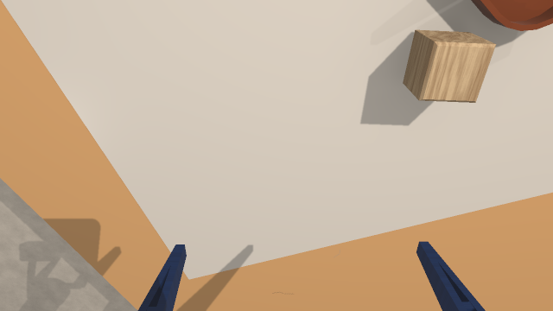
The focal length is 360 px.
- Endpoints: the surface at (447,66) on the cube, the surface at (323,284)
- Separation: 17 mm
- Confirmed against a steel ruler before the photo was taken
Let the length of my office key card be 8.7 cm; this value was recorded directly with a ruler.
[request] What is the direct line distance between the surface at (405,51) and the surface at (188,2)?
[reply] approx. 10.1 cm
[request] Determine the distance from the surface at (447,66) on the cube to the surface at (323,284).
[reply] About 16.8 cm, going by the photo. Is 17 mm a typo?
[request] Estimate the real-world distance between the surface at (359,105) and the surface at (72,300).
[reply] approx. 163.7 cm
